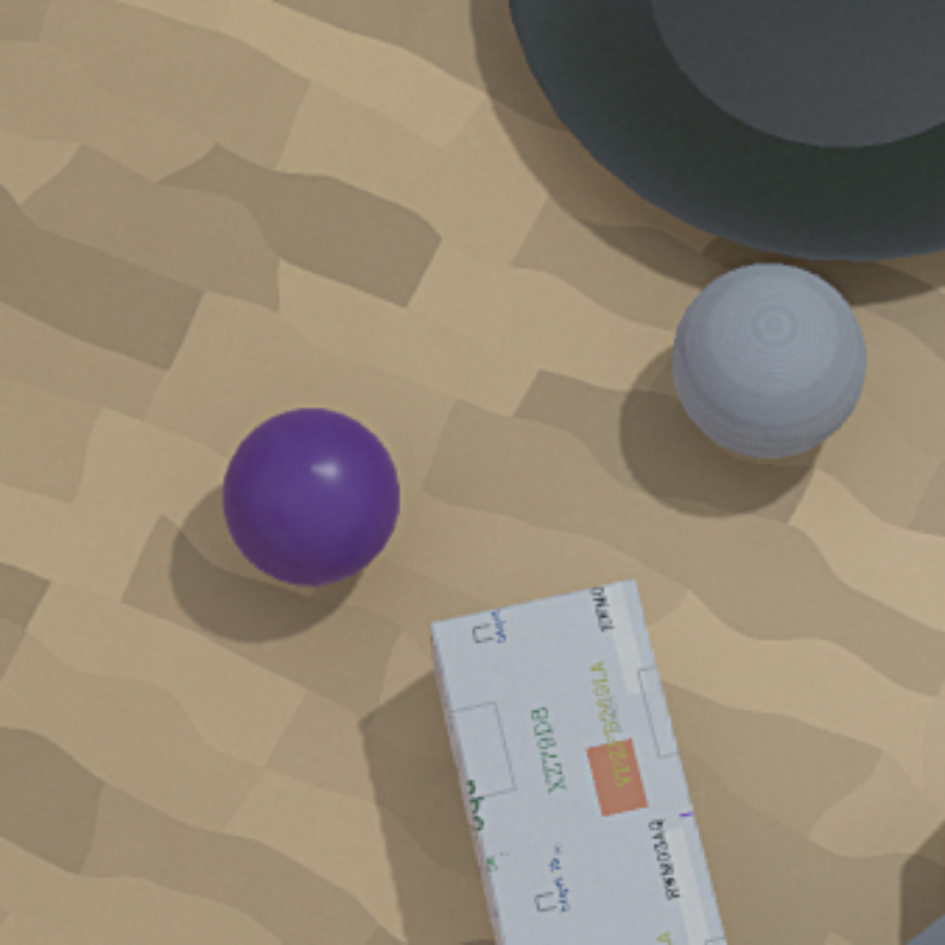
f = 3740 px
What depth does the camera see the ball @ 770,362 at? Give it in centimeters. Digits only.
88.4
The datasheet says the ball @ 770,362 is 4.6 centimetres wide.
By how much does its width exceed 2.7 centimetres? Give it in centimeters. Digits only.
1.9
